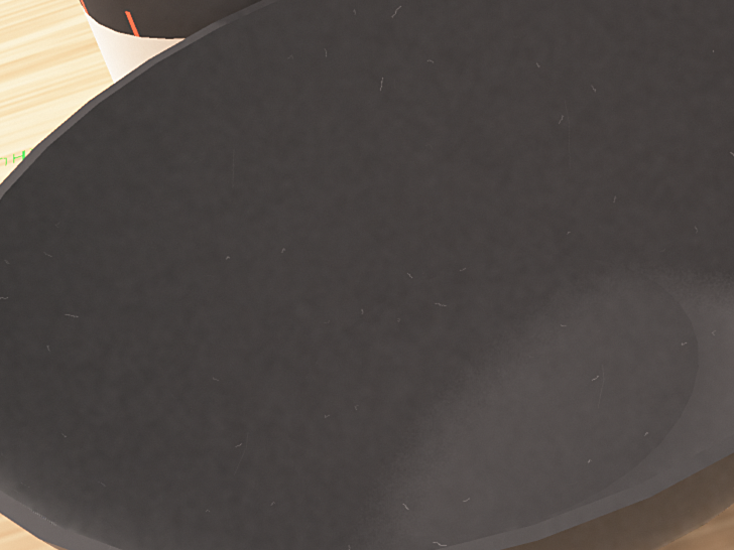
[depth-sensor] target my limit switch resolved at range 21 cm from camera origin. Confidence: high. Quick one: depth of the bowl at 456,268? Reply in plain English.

The range from the camera to the bowl at 456,268 is 38.2 cm.

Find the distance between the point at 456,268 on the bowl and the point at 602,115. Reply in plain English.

In the real scene, the point at 456,268 on the bowl and the point at 602,115 are separated by 4.1 cm, point to point.

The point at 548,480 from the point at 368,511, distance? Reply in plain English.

As the crow flies, the point at 548,480 to the point at 368,511 is 3.1 cm.

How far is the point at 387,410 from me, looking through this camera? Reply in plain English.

The depth at the point at 387,410 is 35.4 cm.

